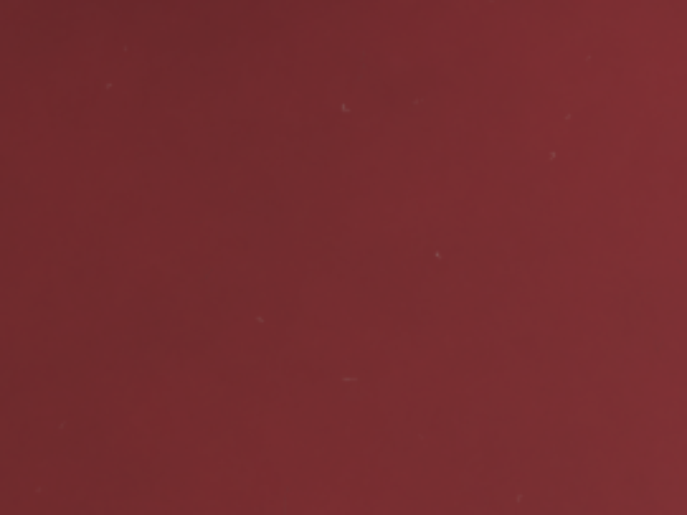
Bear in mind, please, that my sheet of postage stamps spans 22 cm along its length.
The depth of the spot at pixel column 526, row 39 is 43.3 cm.
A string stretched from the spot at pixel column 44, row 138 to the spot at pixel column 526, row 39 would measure 8.1 cm.
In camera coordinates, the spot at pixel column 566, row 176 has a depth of 42.8 cm.
